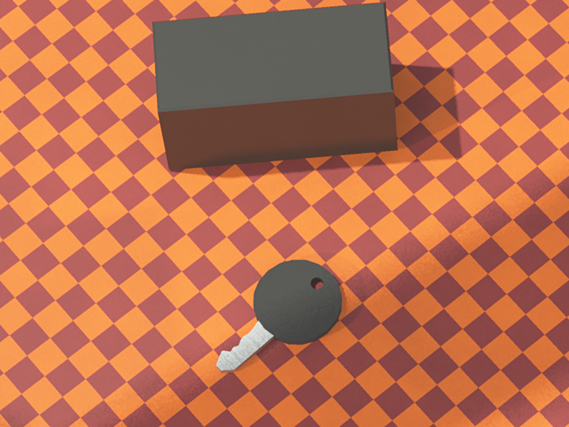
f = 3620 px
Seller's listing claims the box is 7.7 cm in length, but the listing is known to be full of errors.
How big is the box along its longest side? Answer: 7.1 cm
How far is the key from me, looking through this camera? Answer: 110.4 cm
